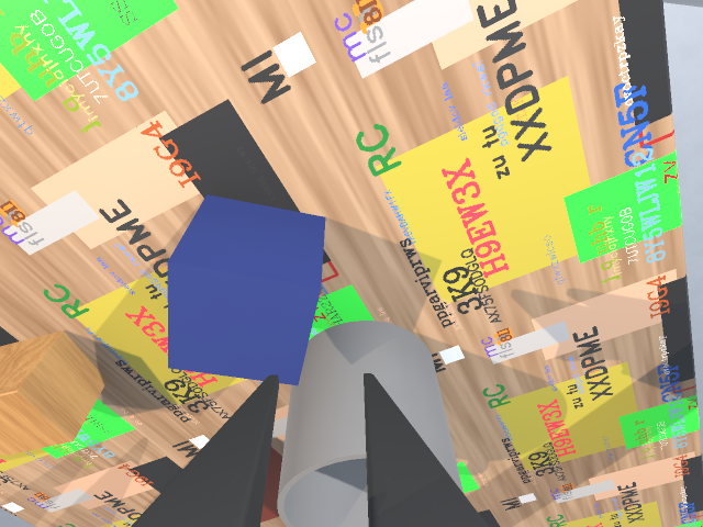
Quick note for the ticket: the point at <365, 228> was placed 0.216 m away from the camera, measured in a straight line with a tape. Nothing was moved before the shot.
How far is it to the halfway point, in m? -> It works out to 0.108m.
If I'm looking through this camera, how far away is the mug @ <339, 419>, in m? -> It's 0.198m away.
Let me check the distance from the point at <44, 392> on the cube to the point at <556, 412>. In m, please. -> I get 0.305m.
